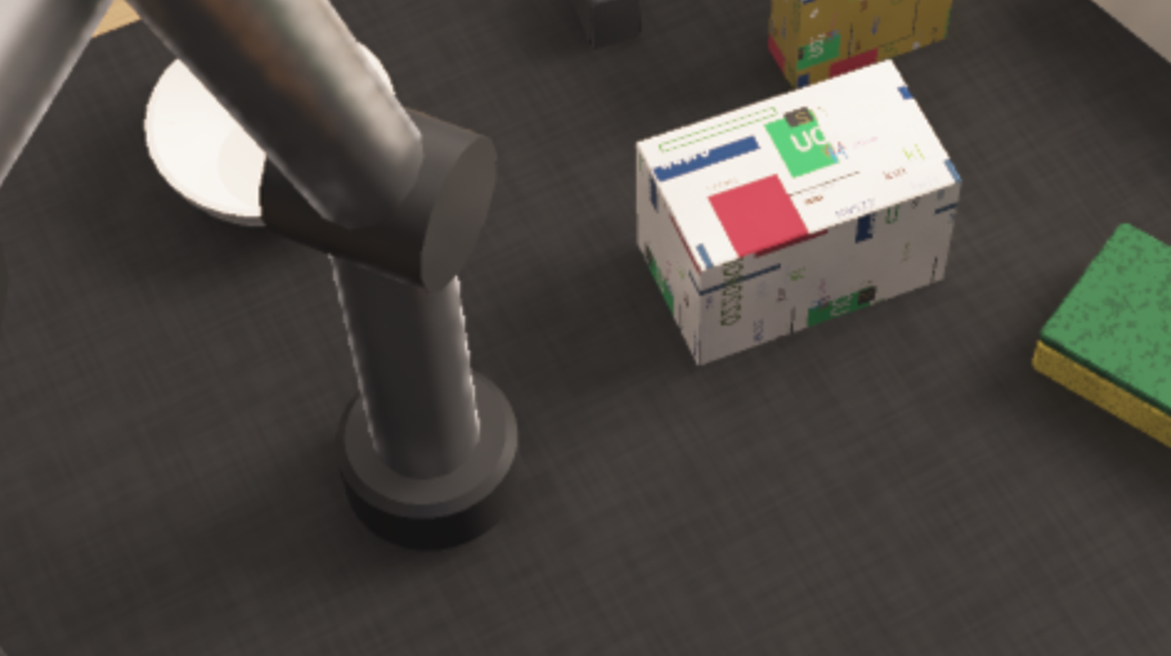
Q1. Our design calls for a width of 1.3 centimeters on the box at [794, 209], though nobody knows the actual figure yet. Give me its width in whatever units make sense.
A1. 12.8 centimeters

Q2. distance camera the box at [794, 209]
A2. 87.4 centimeters

